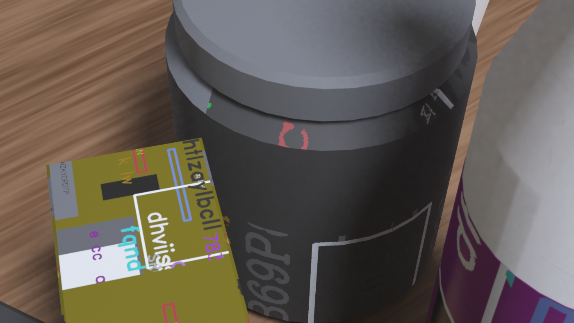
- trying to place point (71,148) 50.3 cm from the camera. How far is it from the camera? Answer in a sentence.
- It's about 34.1 cm away.
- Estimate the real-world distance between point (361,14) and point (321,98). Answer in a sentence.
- It's about 2.8 cm.
